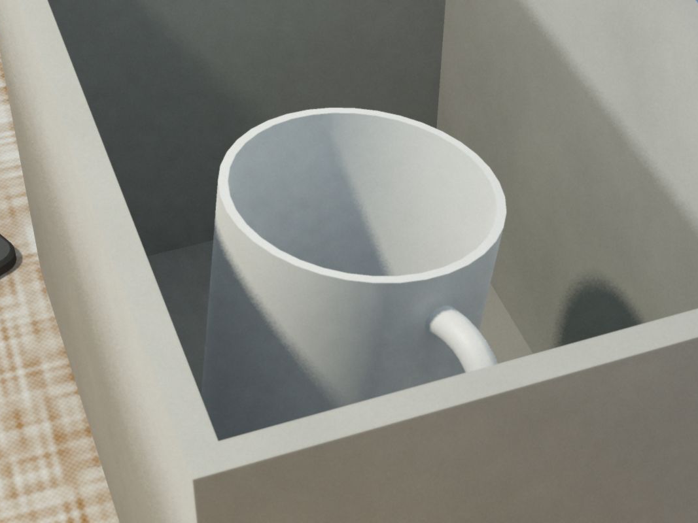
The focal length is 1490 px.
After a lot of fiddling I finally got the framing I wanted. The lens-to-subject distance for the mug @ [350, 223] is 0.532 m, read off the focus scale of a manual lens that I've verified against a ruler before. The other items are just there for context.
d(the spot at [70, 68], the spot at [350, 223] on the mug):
0.132 m
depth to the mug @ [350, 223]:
0.532 m
